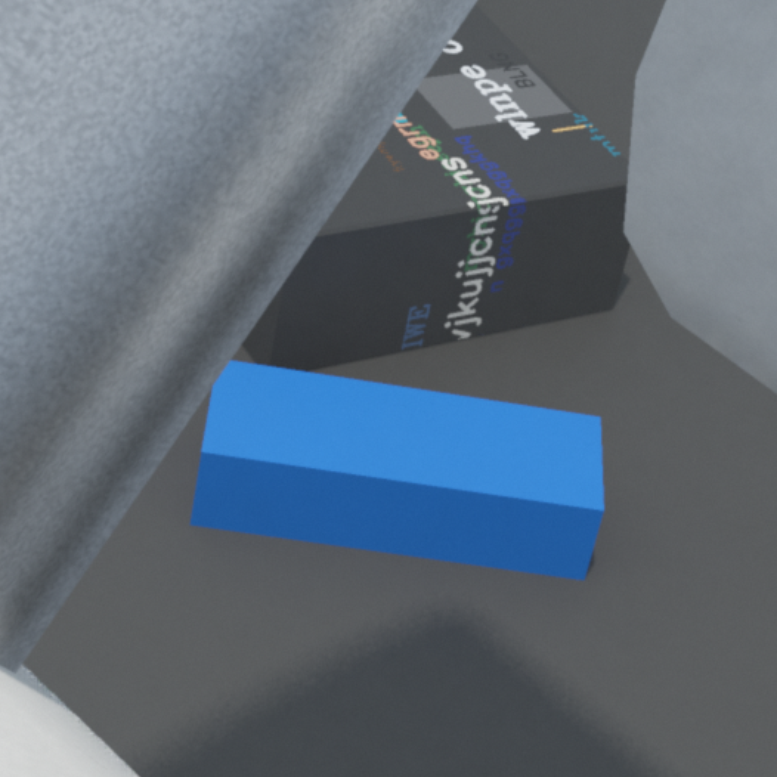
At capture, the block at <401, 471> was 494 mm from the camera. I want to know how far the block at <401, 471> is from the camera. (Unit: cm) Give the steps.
Depth ≈ 49.4 cm (given)
There's nothing to calculate: the depth is 49.4 cm.
